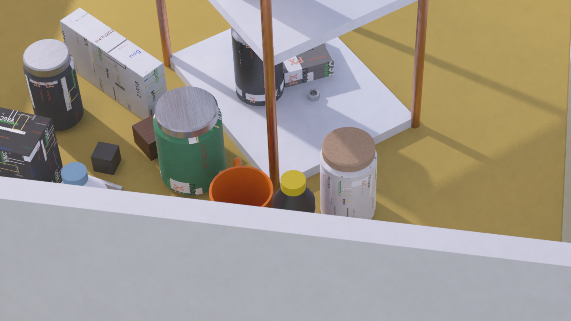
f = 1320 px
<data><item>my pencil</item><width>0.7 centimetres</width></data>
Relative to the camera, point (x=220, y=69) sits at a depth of 184 centimetres.
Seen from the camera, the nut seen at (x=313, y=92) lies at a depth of 180 centimetres.
